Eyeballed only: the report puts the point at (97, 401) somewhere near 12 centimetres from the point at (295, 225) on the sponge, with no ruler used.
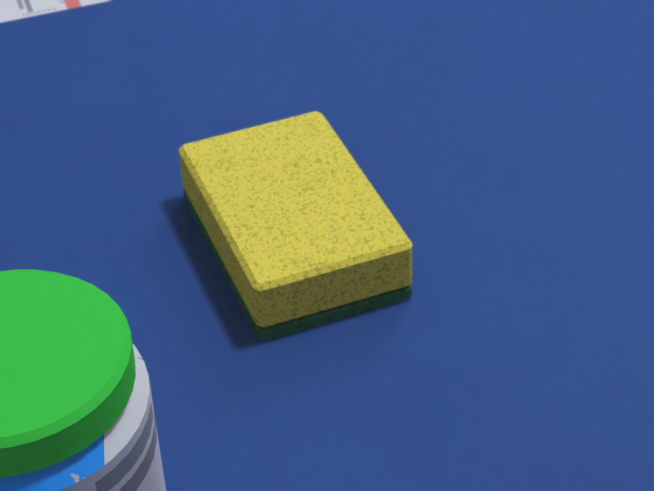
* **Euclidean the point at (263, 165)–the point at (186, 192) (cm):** 4
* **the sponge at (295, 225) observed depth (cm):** 57
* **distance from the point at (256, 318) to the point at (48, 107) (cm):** 19
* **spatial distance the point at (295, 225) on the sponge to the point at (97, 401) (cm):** 19
